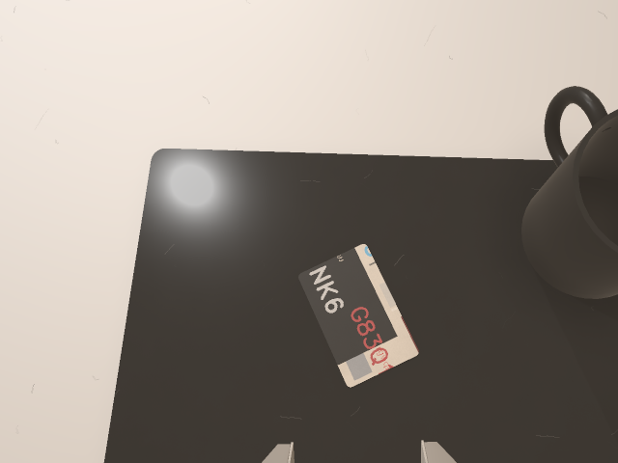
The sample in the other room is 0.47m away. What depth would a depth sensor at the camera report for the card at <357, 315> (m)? about 0.38m
